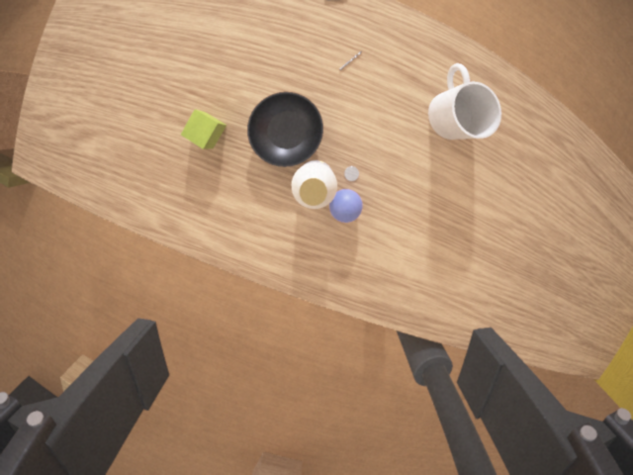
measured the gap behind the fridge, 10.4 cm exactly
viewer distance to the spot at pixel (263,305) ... 145.3 cm
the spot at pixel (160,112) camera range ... 46.4 cm
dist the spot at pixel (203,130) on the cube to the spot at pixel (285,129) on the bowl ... 13 cm
